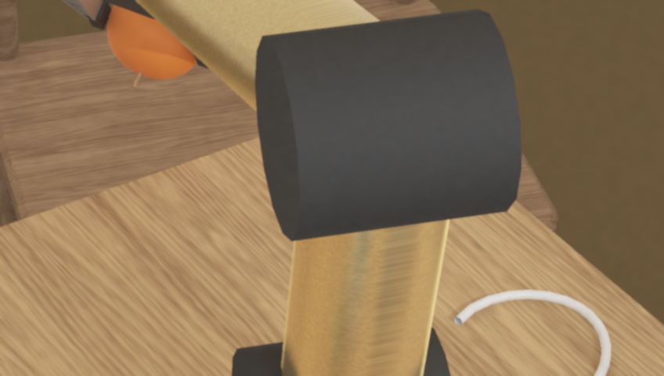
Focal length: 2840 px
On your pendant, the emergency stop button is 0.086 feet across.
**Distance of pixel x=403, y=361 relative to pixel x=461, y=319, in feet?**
1.4

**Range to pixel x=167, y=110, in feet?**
8.3

